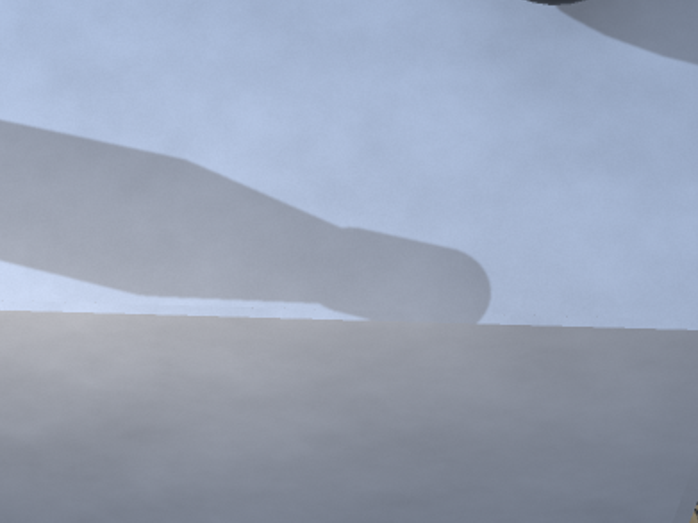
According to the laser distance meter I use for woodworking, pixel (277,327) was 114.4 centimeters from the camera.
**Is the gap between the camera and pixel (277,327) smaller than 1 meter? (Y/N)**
N.

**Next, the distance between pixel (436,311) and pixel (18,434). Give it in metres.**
It comes to 0.25 meters.

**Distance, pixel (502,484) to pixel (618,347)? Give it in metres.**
Straight line: 0.171 meters.

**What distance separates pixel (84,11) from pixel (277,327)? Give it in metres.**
Straight line: 0.196 meters.

